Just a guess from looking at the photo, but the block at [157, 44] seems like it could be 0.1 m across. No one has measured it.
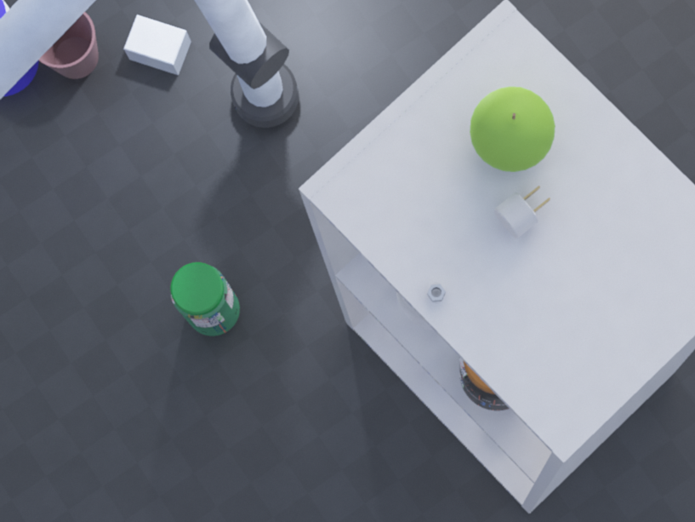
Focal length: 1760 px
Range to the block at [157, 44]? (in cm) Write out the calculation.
Physical size ≈ 7.0 cm
Opposite edges: (129, 35), (185, 54)
Size in the image = sqrt((185 - 129)^2 + (54 - 35)^2) = 59 px
Distance from the camera = focal length * physical size / size in the image = 1760 * 7.0 / 59 = 208.8 cm
